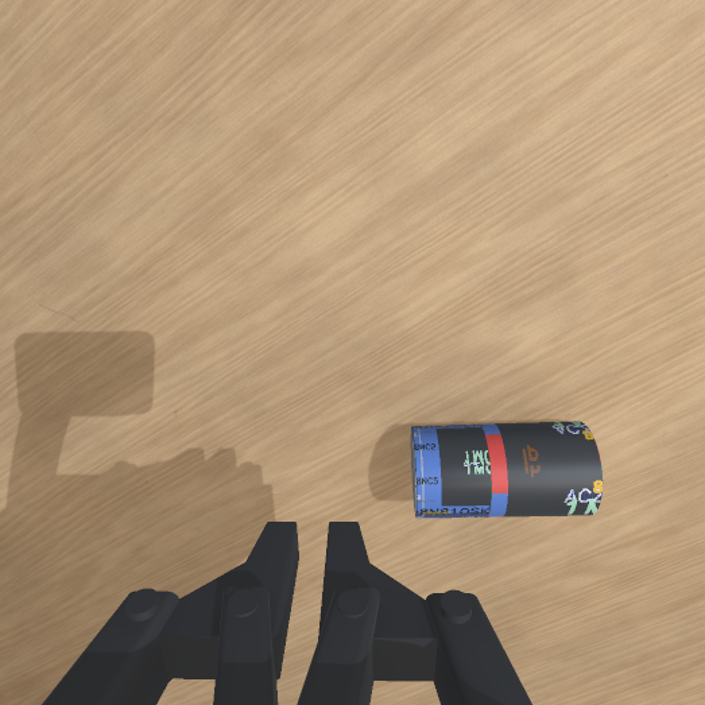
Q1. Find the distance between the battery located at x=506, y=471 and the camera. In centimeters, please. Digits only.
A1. 16.3

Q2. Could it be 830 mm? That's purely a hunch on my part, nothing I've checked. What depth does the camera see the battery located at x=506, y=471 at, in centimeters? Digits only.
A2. 16.3

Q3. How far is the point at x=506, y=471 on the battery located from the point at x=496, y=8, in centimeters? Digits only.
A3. 13.8

